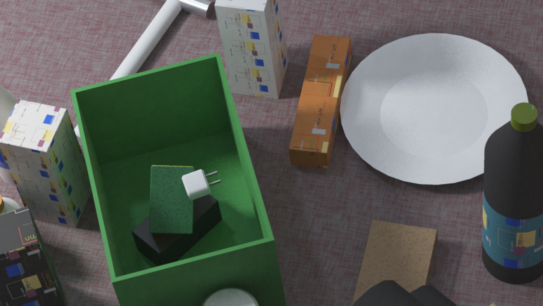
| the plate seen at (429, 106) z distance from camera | 2.17 m |
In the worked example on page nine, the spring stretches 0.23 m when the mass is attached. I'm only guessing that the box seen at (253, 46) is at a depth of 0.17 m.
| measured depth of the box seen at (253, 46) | 2.12 m |
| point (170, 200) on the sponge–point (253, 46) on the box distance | 0.26 m |
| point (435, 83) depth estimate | 2.19 m |
